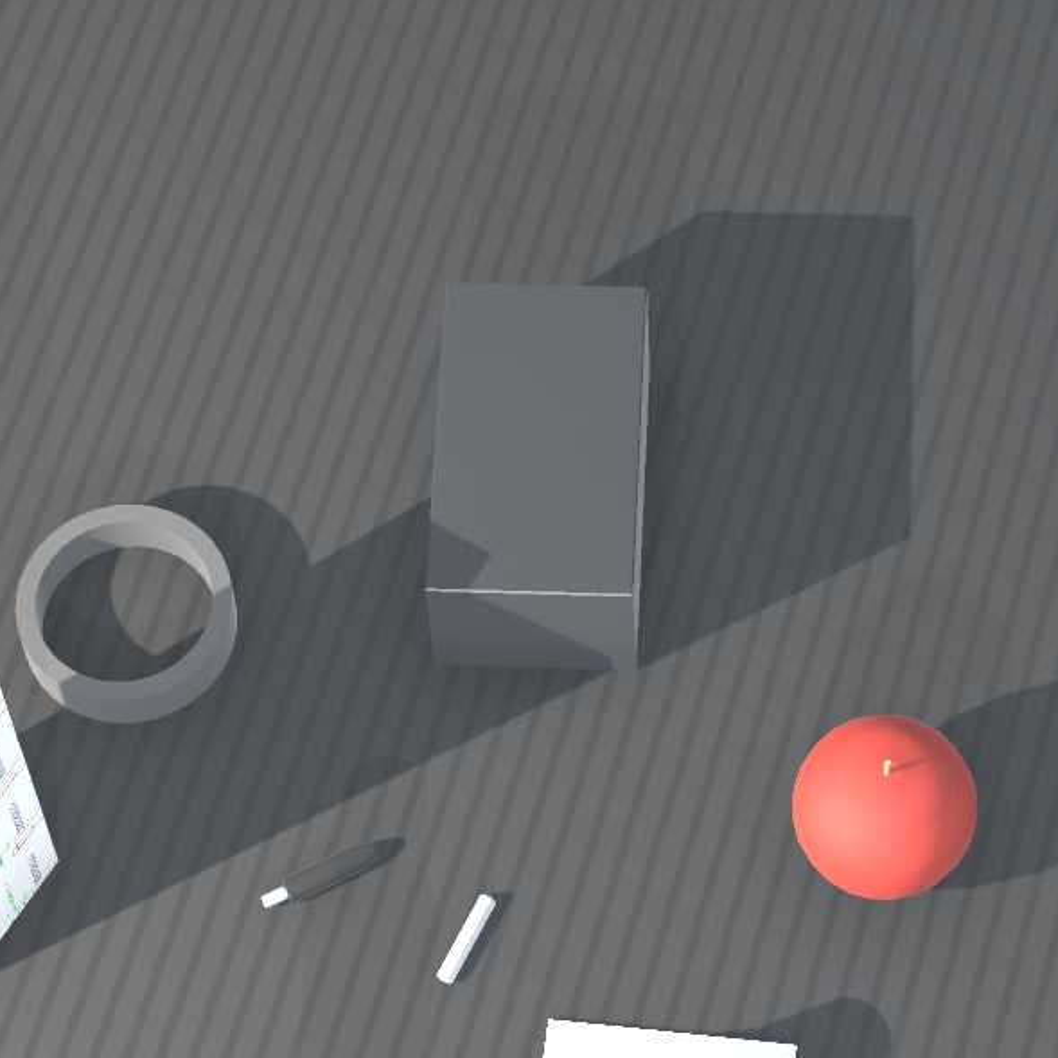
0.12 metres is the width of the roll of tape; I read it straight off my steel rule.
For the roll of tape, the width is 0.12 metres.
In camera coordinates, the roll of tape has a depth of 2.58 metres.
